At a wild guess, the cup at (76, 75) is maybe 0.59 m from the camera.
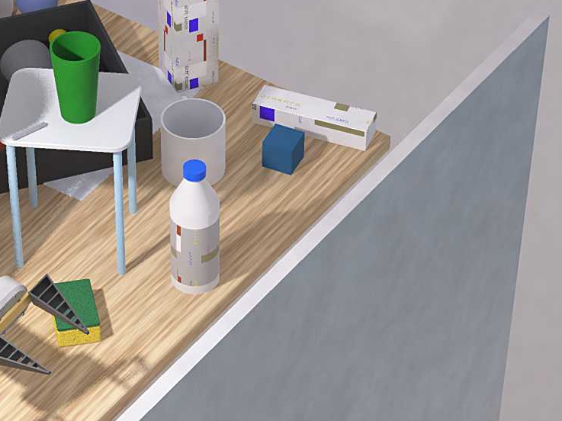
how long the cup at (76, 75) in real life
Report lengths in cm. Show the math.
Depth ≈ 285.2 cm
Opposite edges: (75, 31), (75, 123)
Size in pixels = 123 − 31 = 92 px
Focal length ≈ 2210 px
Real size = depth × size in pixels / focal length = 285.2 × 92 / 2210 = 11.9 cm
